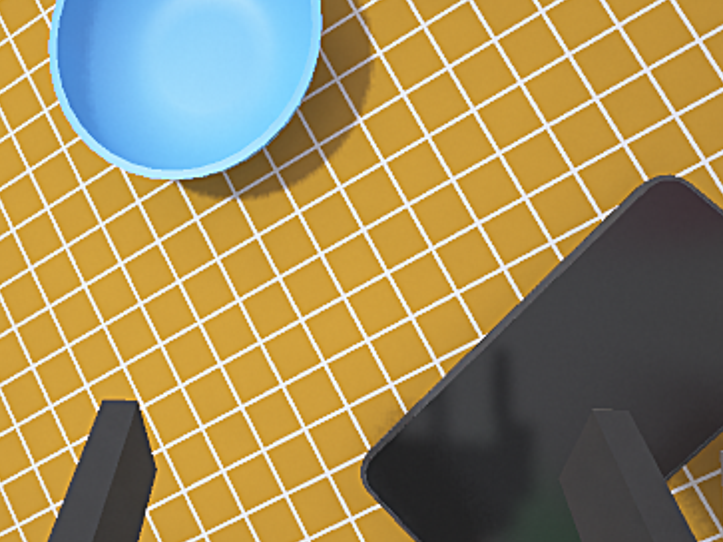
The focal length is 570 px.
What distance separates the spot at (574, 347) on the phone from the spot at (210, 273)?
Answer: Around 12.9 centimetres, point to point.
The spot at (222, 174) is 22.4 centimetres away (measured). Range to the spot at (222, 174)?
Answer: I'll go with the given 22.4 centimetres.
